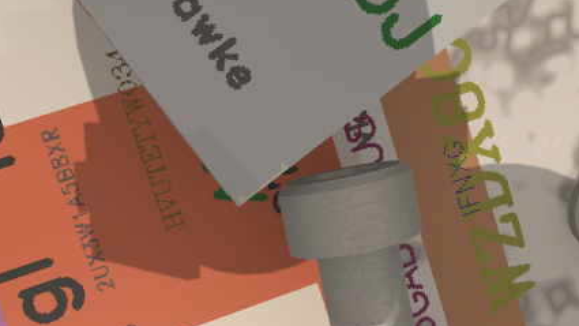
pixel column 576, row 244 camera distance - 0.184 metres.
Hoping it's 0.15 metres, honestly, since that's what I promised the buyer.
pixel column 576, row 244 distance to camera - 0.184 metres.
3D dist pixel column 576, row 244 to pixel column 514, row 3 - 0.066 metres.
